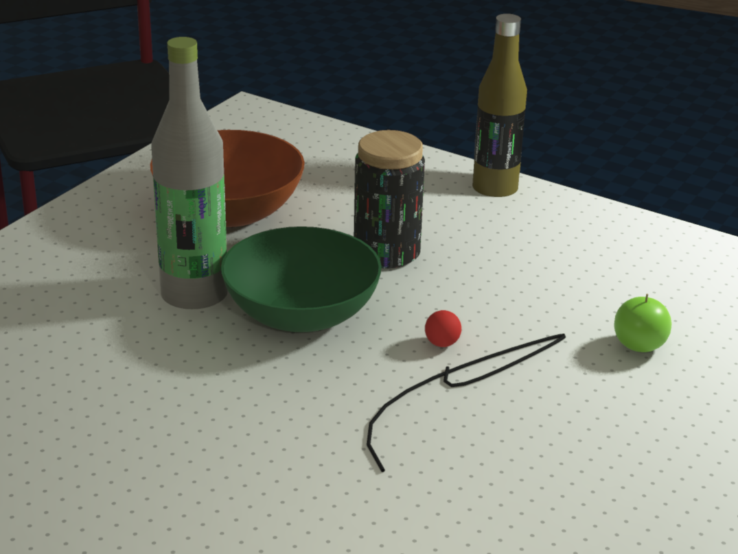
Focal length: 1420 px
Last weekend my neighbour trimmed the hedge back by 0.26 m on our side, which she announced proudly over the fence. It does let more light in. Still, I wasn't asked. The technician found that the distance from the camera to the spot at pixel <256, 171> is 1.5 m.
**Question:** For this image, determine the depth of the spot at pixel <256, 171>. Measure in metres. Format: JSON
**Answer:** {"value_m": 1.5}

